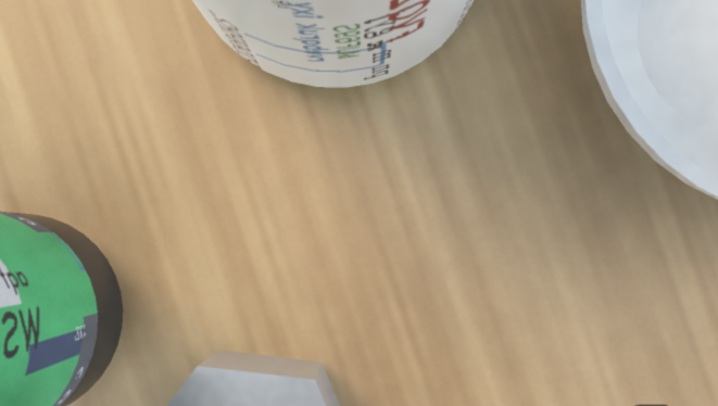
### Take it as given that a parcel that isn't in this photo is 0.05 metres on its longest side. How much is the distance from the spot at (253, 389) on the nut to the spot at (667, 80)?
About 0.11 metres

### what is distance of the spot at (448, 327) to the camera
About 0.16 metres

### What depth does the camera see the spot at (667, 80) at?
About 0.15 metres

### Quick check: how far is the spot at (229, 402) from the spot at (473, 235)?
About 0.06 metres

